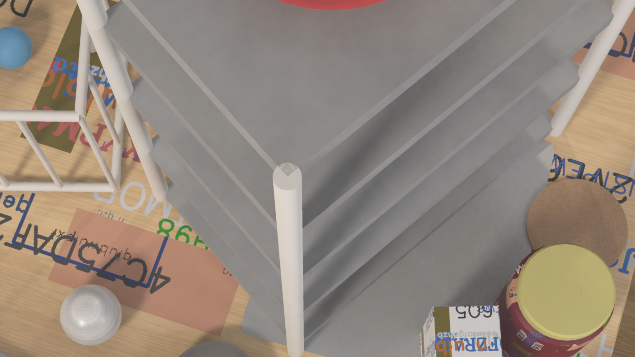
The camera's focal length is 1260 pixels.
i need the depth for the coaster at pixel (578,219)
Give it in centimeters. 122.9 cm
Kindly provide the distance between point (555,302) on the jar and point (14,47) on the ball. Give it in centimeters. 58.3 cm
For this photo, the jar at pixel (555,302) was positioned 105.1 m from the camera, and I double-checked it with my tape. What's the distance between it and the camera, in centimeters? I think there's been a mix-up: it looks like 105.1 cm, not 105.1 m.
